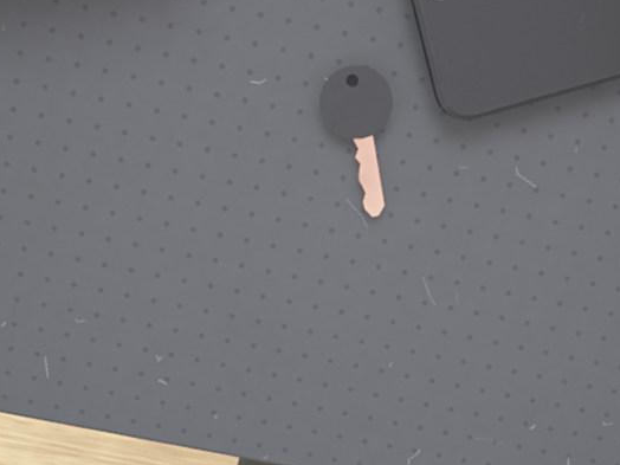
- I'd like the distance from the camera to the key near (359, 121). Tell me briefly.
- Depth: 9 in.
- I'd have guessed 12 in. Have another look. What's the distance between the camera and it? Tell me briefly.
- Maybe 9 in.
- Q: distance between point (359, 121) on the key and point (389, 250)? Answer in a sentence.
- It comes to 2 in.
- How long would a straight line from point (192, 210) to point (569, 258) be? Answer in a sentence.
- They're about 5 in apart.
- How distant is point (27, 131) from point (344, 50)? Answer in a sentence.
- That's roughly 4 in.
